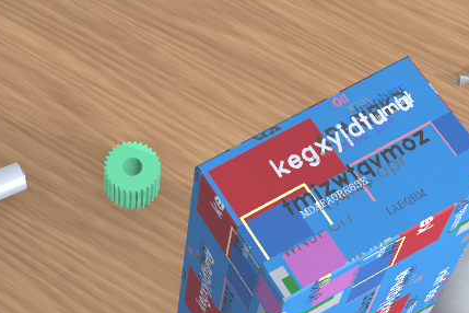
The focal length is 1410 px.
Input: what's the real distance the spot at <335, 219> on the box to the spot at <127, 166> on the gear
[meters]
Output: About 0.215 metres
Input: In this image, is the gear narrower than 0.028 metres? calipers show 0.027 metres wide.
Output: Yes
